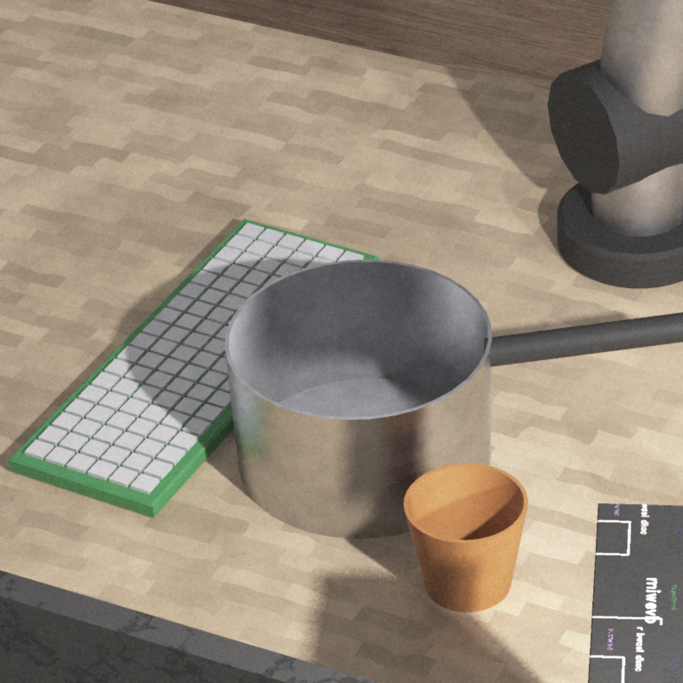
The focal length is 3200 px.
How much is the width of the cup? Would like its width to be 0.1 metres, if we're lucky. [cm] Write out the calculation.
Distance ≈ 227.8 cm
Endpoints: (408, 524), (518, 548)
Size in pixels = sqrt((518 - 408)^2 + (548 - 524)^2) = 113 px
Actual size = distance * size in pixels / focal length = 227.8 * 113 / 3200 = 8.0 cm
